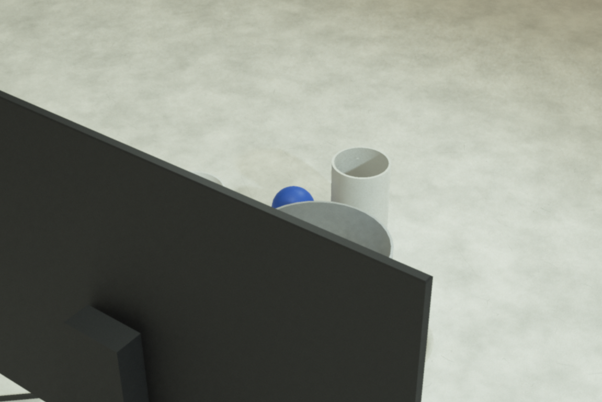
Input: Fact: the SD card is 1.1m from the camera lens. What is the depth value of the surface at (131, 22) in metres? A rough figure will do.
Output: ~1.83m
